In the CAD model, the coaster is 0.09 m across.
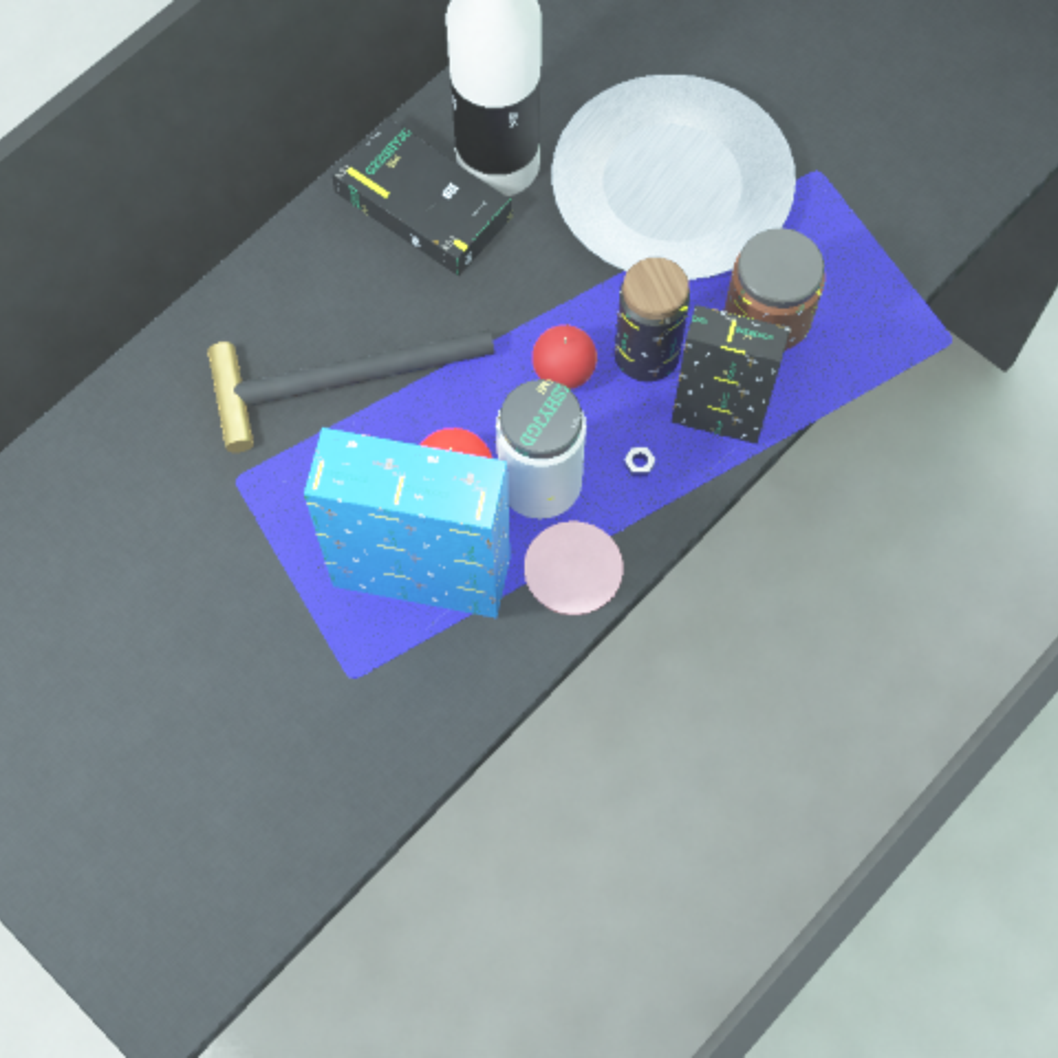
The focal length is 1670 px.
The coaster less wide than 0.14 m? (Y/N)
Y.
